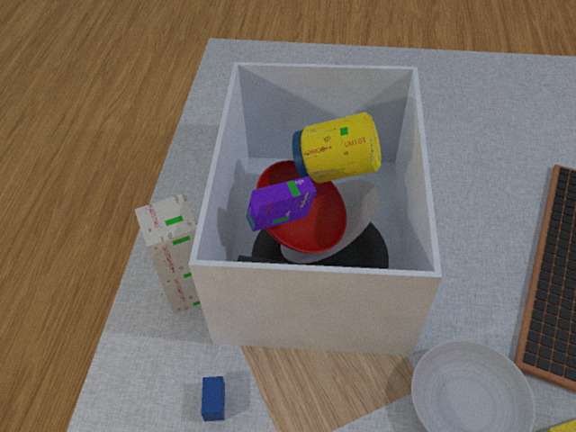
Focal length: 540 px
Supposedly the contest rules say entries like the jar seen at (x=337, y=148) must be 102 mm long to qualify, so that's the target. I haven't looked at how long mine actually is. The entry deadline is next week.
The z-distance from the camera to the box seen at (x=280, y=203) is 734 mm.
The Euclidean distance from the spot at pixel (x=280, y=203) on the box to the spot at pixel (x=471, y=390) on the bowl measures 378 mm.
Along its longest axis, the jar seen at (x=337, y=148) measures 130 mm.
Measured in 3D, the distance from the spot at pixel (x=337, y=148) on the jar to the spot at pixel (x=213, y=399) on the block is 389 mm.
